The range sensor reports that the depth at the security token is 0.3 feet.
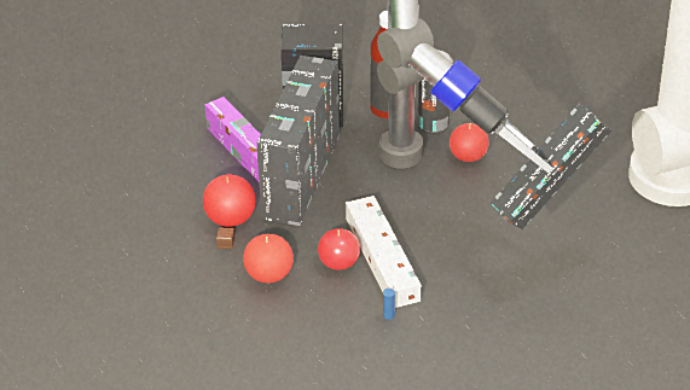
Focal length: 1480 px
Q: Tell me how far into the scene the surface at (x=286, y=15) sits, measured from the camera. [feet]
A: Close to 8.8 feet.
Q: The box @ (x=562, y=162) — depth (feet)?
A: Roughly 6.7 feet from the viewpoint.
